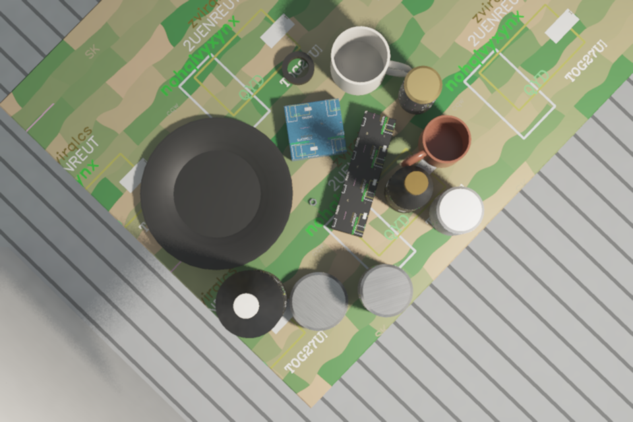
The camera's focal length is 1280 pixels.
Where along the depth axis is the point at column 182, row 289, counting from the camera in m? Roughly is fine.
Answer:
About 2.8 m.
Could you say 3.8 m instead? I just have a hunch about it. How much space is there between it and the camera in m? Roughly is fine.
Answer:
About 2.8 m.
